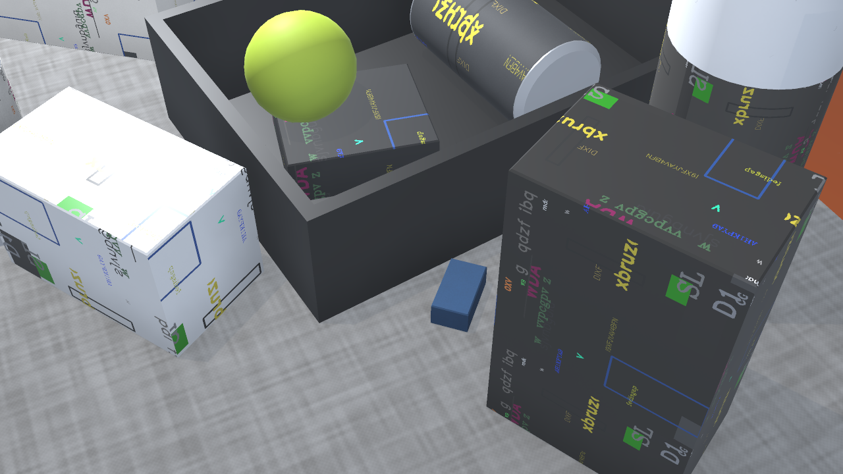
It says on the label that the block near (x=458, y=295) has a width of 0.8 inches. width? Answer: 0.8 inches
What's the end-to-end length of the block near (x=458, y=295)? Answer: 1.4 inches end to end.
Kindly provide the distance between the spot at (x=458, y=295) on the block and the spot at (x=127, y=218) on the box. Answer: I get 6.2 inches.
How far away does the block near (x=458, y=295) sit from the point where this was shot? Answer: The depth is 17.9 inches.
